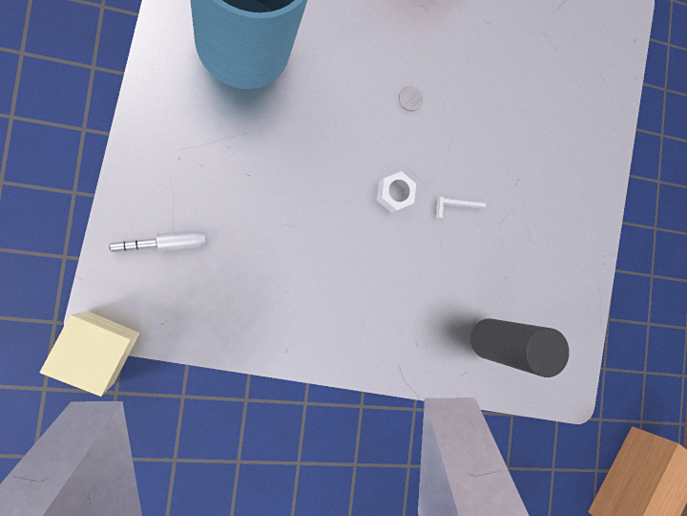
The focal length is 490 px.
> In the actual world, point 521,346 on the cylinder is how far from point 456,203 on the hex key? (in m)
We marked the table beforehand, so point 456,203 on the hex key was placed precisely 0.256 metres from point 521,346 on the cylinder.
0.256 metres
